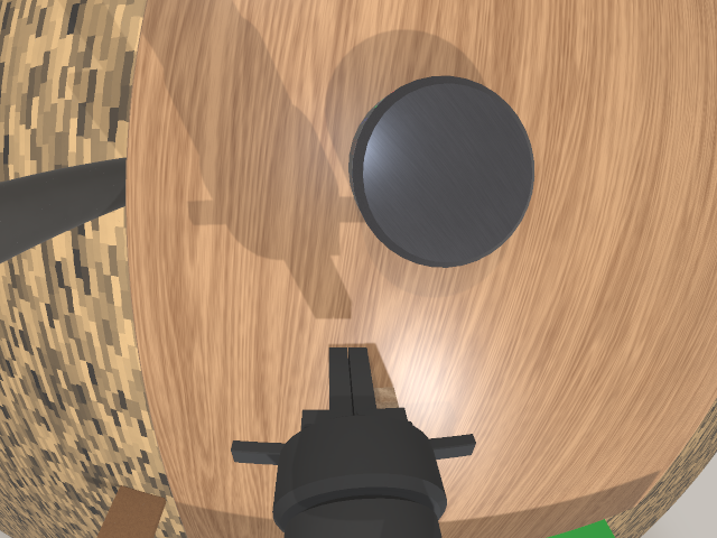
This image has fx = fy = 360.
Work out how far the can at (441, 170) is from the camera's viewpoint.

14 cm

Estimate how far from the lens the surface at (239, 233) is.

18 cm

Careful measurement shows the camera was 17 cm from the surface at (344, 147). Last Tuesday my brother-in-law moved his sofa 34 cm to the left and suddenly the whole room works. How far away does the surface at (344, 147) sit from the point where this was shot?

17 cm

